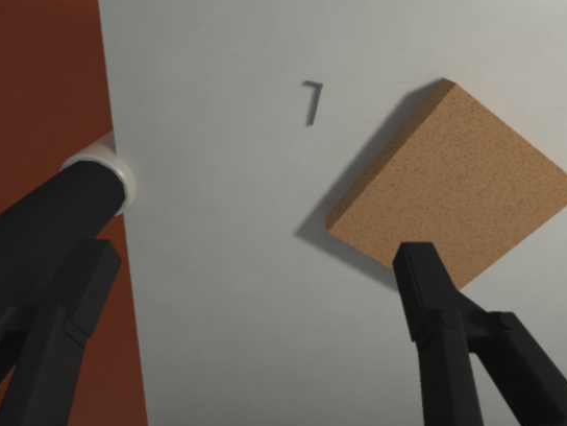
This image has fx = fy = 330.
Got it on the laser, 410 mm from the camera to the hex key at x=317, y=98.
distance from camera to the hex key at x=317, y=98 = 410 mm
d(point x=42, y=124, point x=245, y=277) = 1396 mm
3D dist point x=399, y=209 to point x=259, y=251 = 225 mm
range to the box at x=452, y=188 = 428 mm
